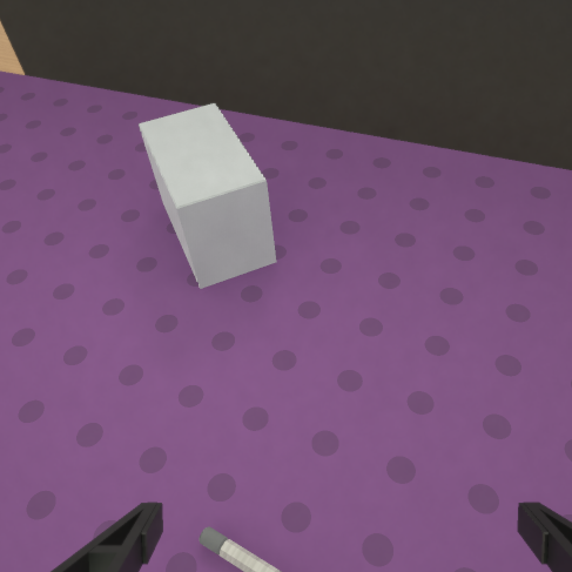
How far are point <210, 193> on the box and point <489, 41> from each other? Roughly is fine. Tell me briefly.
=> 0.38 metres or so.
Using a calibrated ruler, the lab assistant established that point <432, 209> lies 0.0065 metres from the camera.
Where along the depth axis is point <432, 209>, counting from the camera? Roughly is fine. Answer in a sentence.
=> That 0.0065 metres doesn't fit this picture. I'd estimate 0.37 metres.
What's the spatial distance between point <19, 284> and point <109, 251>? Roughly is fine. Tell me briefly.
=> Close to 0.06 metres.
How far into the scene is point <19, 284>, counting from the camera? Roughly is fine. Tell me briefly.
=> Depth: 0.35 metres.
